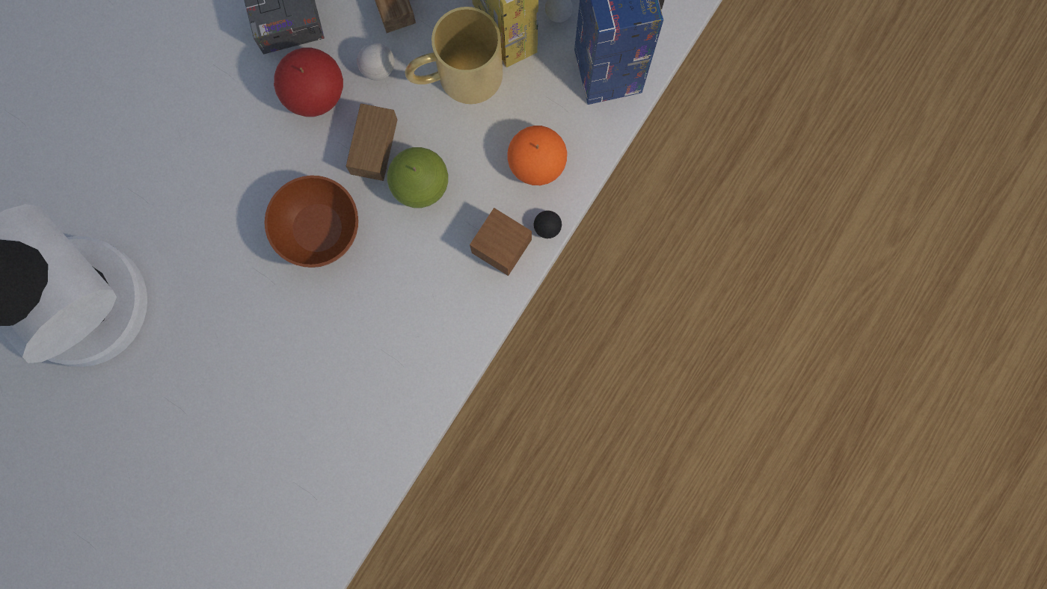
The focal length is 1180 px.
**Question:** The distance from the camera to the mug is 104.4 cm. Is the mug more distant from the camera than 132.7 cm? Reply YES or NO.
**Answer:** NO

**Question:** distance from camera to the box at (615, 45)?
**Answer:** 90.6 cm

